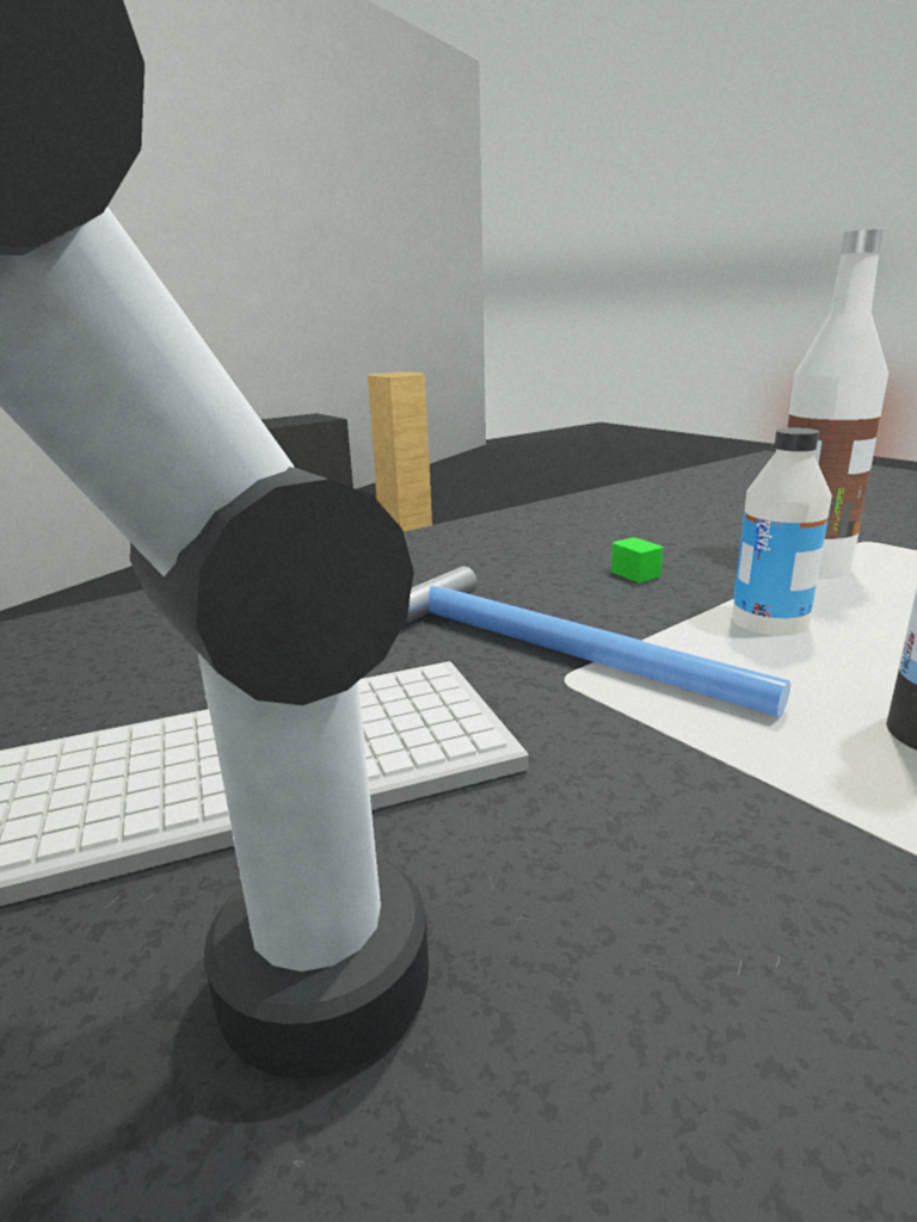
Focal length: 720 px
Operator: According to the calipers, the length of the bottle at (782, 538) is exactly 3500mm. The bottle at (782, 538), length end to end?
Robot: I think there's been a mix-up: it looks like 160mm, not 3500mm.
